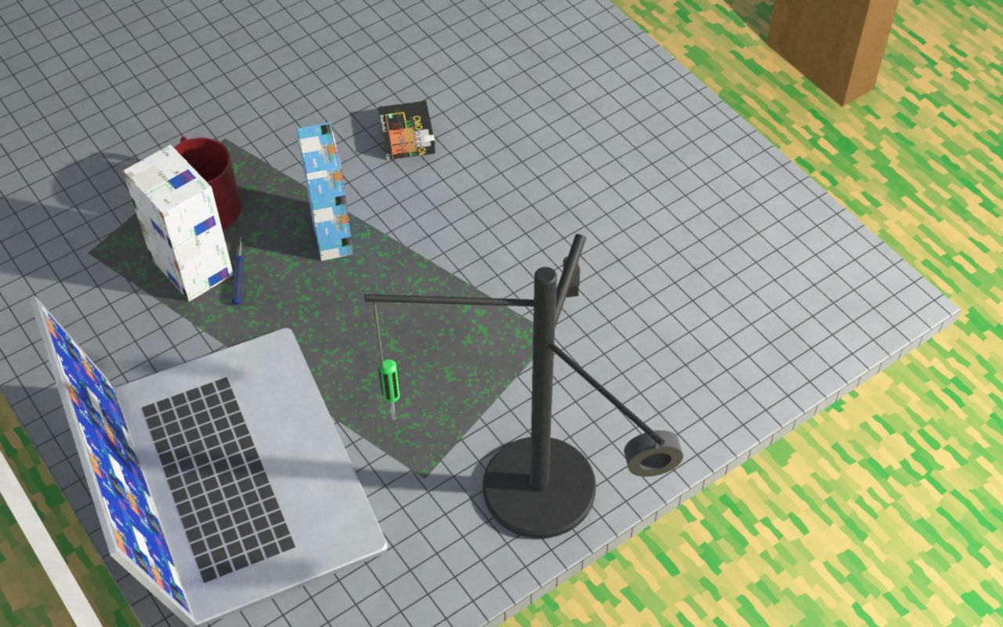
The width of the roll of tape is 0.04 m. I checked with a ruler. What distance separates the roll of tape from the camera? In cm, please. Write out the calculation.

Physical span ≈ 4.0 cm, as given
Endpoints: (626, 461), (679, 445)
Span in pixels = √((679 - 626)² + (461 - 445)²) = 55 px
Focal length ≈ 1420 px
Depth = focal length × physical span / span in pixels = 1420 × 4.0 / 55 = 103.3 cm
